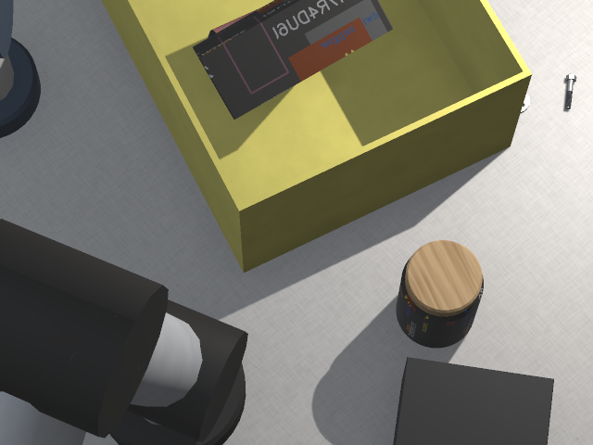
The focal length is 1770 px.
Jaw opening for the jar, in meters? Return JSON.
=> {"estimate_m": 0.07}
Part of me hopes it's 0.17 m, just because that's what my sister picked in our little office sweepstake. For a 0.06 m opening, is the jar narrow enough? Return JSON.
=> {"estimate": false}
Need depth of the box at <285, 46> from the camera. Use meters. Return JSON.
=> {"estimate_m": 1.65}
